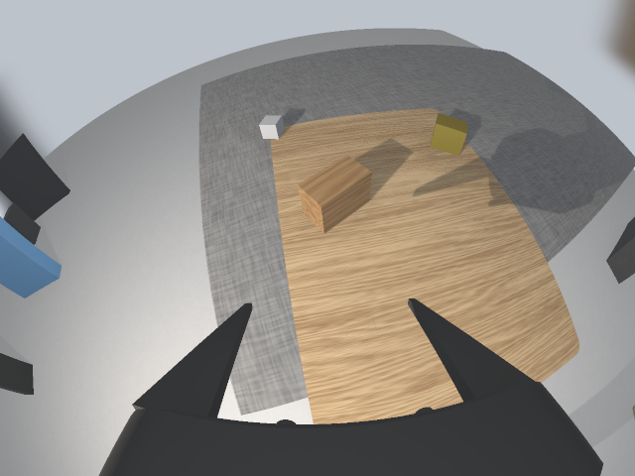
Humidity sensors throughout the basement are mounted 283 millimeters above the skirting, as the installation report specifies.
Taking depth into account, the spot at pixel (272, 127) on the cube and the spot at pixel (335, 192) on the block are 177 millimeters apart.
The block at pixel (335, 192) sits 226 millimeters from the camera.
